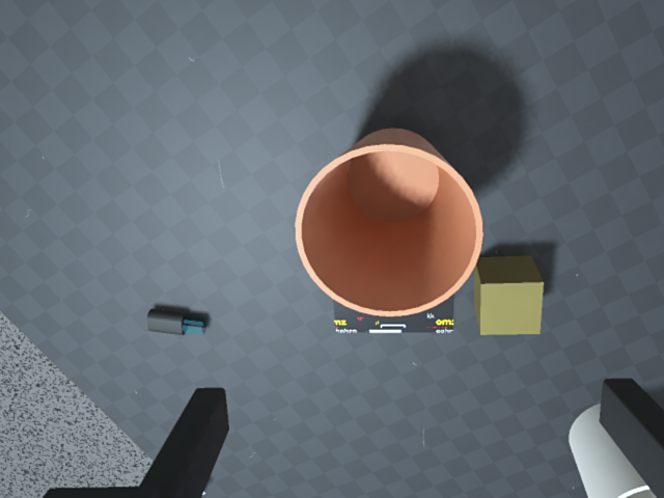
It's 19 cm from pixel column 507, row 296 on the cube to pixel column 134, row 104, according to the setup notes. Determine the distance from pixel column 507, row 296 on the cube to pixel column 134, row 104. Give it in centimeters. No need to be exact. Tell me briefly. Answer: It's 19 cm, as stated.
